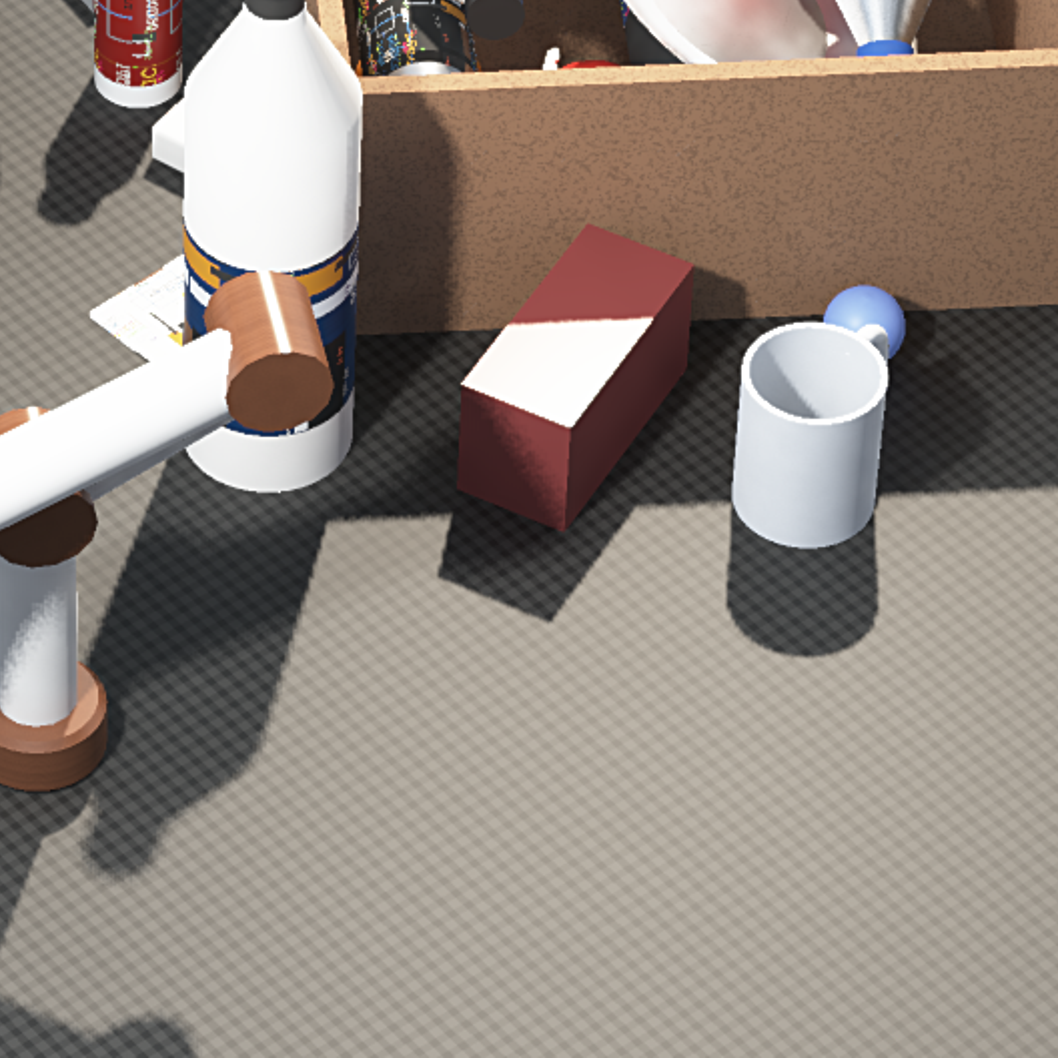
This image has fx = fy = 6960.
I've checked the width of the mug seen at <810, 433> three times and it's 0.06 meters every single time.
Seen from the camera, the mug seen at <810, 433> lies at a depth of 2.88 meters.
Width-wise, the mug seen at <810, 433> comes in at 0.06 meters.
